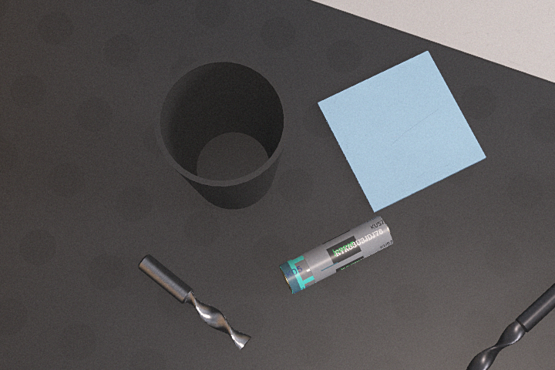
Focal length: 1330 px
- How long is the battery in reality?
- It measures roughly 6.6 centimetres.
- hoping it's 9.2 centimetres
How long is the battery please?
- That's around 6.6 centimetres.
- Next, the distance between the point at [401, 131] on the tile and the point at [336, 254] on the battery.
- I'd say 8.8 centimetres.
